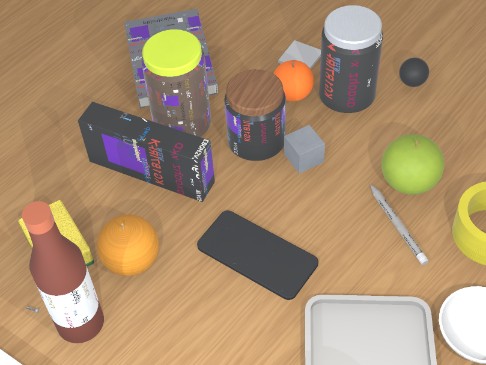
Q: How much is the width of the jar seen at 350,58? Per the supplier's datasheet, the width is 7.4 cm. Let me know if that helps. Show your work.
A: Actual size = 7.4 cm (from the question)
No estimate is needed, so the answer is 7.4 cm.
